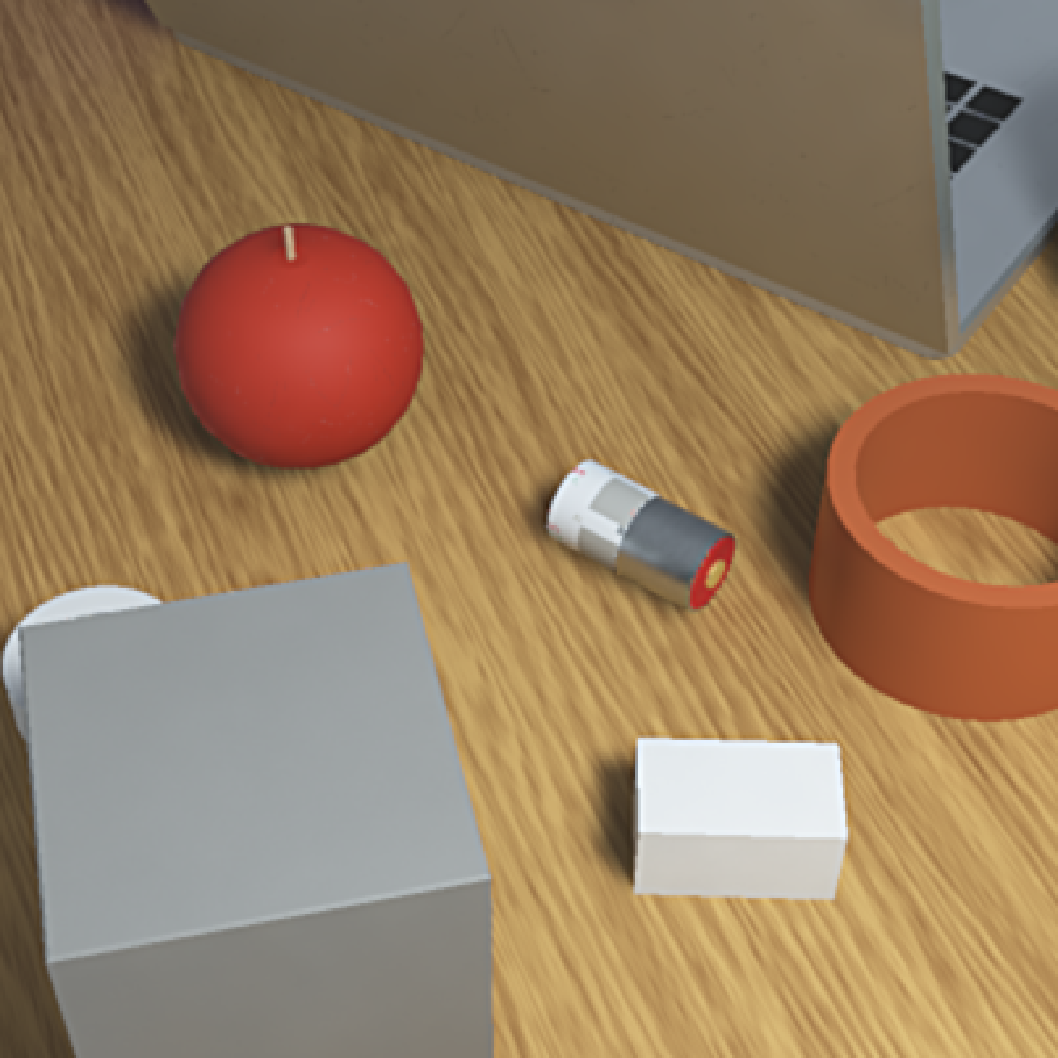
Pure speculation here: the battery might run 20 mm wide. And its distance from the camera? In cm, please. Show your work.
Physical span ≈ 2.5 cm
Opposite edges: (620, 574), (661, 498)
Span in the image = √((661 − 620)² + (574 − 498)²) = 86 px
Focal length ≈ 1990 px
Depth = focal length × physical span / span in the image = 1990 × 2.5 / 86 = 57.8 cm
